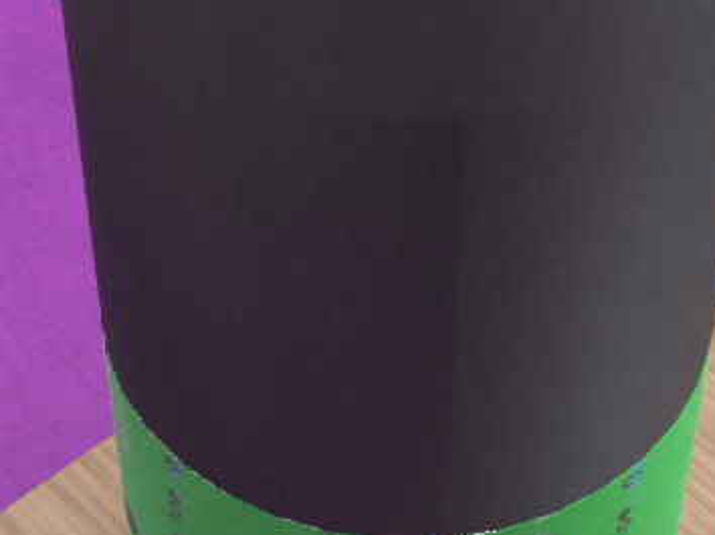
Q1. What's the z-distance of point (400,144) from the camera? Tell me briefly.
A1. Close to 24.1 centimetres.

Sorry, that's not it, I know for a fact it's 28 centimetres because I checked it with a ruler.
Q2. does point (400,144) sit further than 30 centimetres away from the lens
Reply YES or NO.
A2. NO

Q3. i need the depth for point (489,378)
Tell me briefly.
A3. 31.7 centimetres.

